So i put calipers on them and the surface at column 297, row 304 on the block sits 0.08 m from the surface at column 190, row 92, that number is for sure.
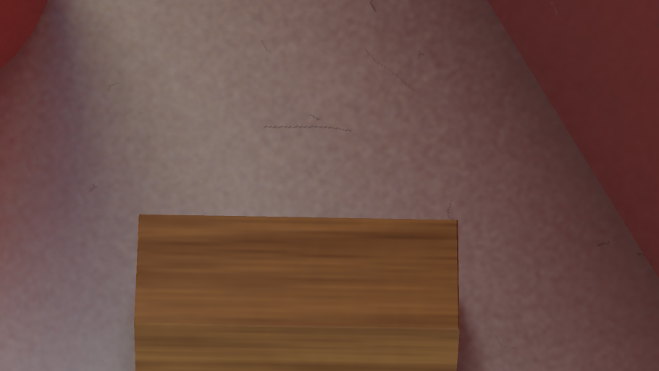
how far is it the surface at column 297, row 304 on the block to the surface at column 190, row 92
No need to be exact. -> 0.08 m.
